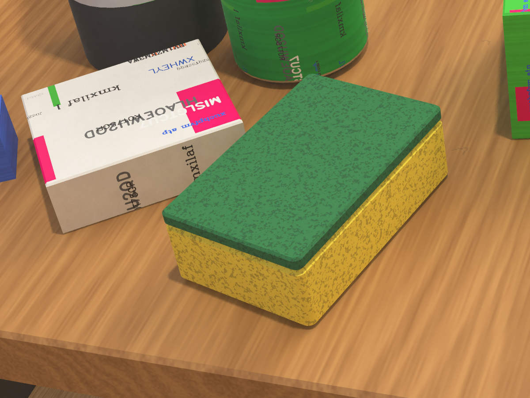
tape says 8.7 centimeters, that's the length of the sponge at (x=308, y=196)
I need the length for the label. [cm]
8.7 centimeters

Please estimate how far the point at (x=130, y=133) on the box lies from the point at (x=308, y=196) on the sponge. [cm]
approx. 8.4 centimeters

